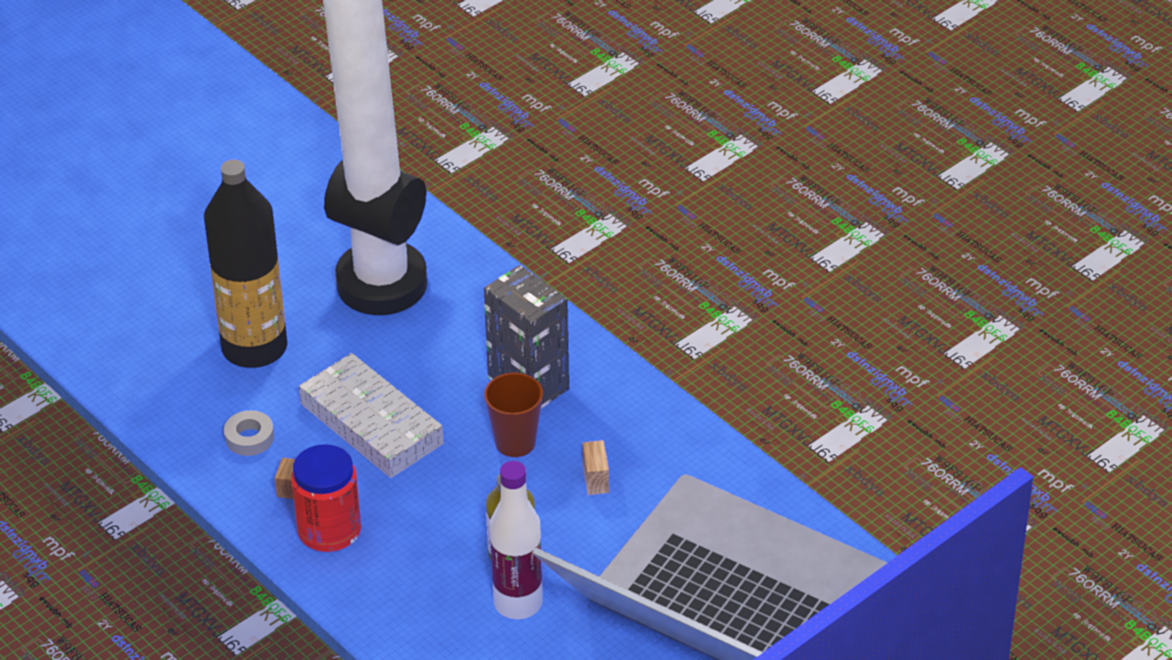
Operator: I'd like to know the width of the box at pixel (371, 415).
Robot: Approx. 0.1 meters
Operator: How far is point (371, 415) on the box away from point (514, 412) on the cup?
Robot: Approx. 0.2 meters
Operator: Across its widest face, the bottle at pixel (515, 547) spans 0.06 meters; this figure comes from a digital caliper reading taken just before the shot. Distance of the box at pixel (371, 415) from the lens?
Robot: Approx. 3.95 meters
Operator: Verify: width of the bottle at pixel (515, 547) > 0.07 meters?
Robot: Nope
